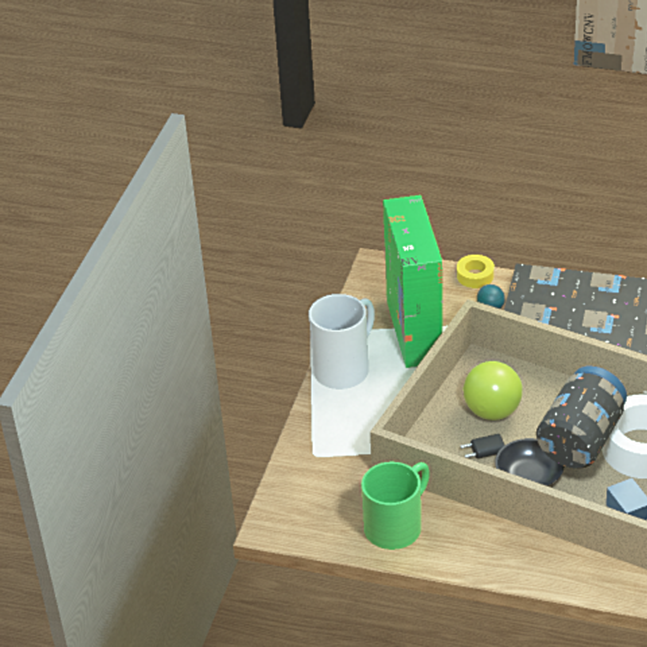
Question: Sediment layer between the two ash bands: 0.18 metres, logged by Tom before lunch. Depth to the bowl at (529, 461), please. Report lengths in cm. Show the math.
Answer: Physical size: about 8.8 cm
Edge pixels: (502, 449), (563, 470)
Size in pixels = sqrt((563 - 502)^2 + (470 - 449)^2) = 65 px
Focal length: about 1780 px
Depth = focal length * physical size / size in pixels = 1780 * 8.8 / 65 = 241.0 cm
